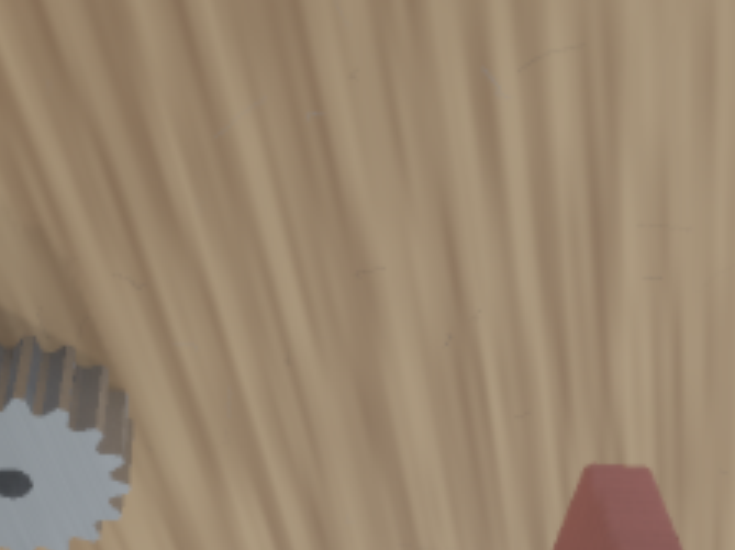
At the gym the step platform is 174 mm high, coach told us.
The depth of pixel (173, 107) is 176 mm.
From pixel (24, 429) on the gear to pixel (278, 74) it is 73 mm.
